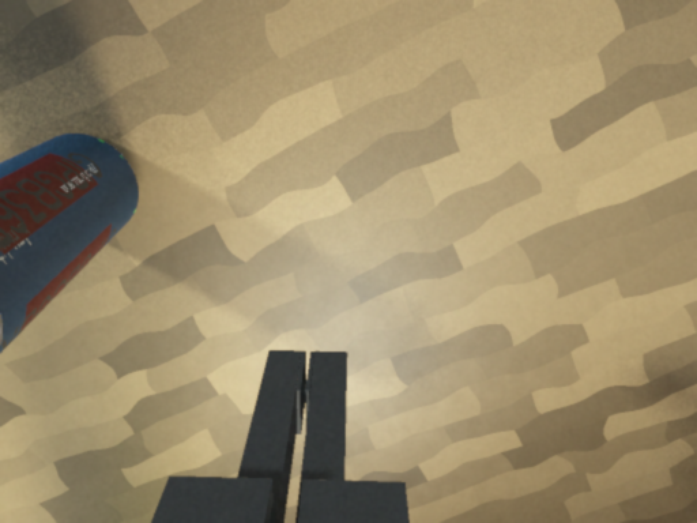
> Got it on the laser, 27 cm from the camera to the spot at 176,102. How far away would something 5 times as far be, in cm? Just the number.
135
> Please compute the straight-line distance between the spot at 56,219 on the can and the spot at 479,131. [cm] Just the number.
19.4
